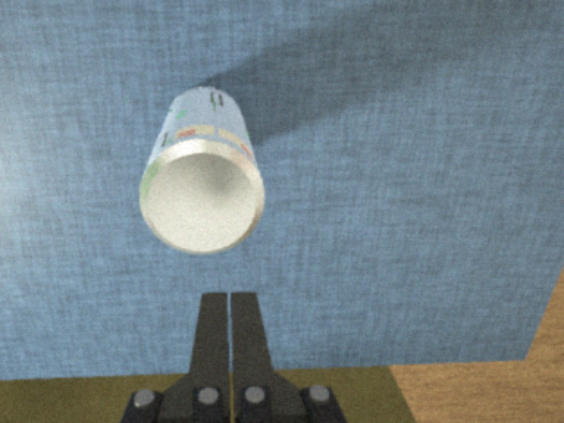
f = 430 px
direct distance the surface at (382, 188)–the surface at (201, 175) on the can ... 199 millimeters
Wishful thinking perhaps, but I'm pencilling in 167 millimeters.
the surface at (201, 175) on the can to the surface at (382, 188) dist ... 199 millimeters
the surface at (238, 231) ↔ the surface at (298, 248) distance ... 171 millimeters
